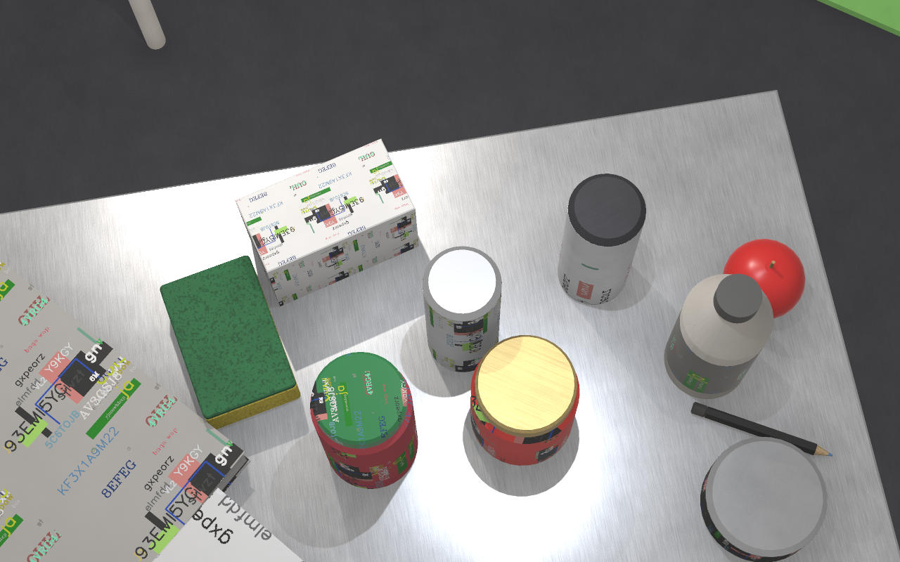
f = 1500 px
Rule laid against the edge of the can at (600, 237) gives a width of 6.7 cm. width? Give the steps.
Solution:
Real span ≈ 6.7 cm (your figure)
Answer: 6.7 cm
